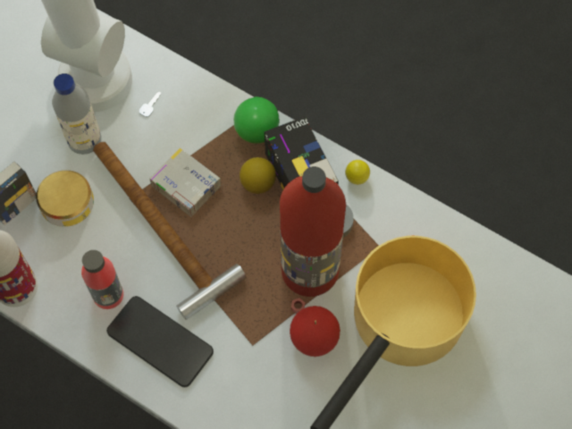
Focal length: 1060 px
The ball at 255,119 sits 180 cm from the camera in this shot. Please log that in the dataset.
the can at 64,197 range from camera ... 178 cm
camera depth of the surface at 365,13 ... 309 cm
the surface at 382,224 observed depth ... 180 cm
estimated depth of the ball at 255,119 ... 180 cm
